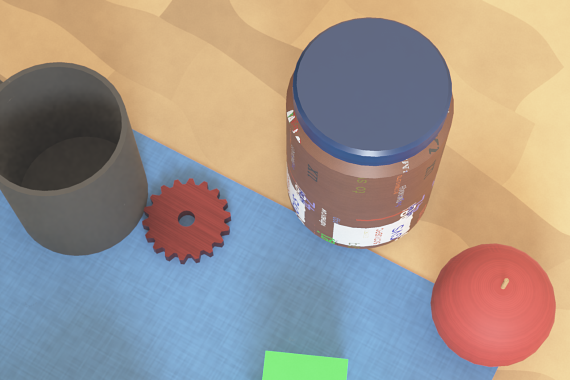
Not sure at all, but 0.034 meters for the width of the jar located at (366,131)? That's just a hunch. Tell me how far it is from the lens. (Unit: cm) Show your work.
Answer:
True size ≈ 8.4 cm
Edge pixels: (286, 133), (448, 133)
Apparent size = 448 - 286 = 162 px
Focal length ≈ 1050 px
Distance = focal length · true size / apparent size = 1050 · 8.4 / 162 = 54.4 cm
